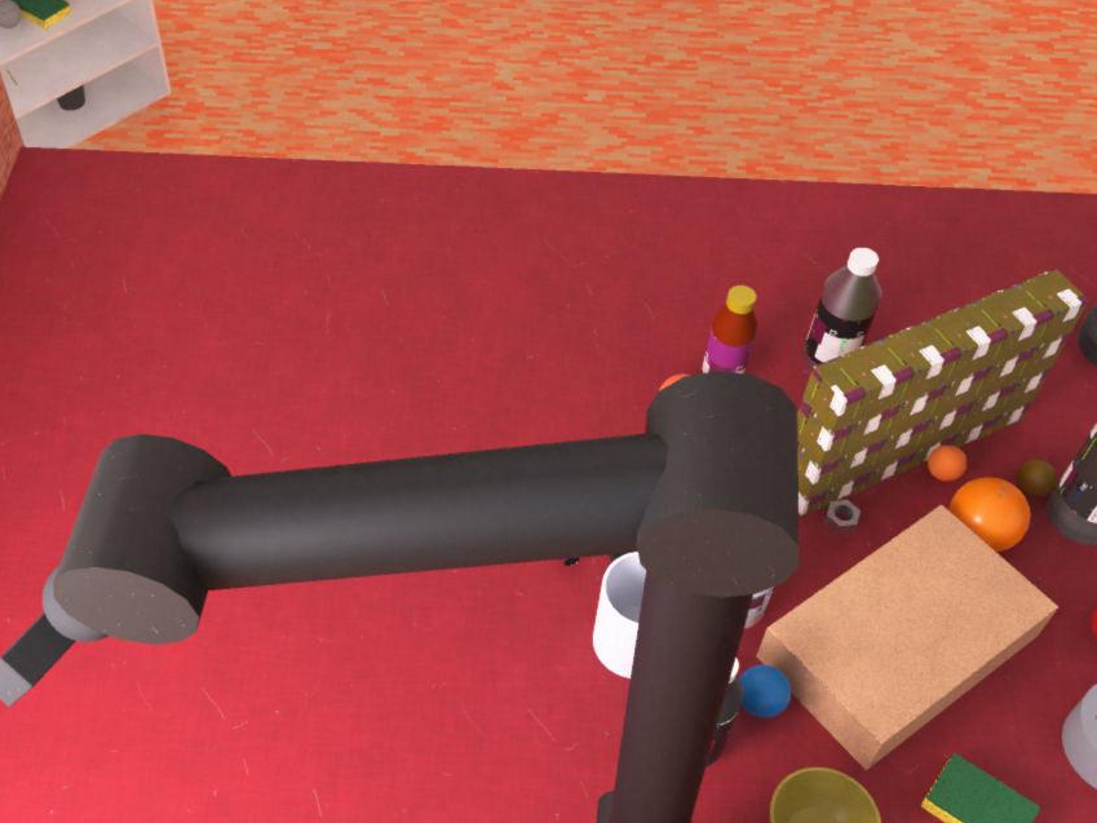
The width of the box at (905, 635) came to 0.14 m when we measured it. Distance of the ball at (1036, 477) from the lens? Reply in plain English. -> It's 1.28 m away.
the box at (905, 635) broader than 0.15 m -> no
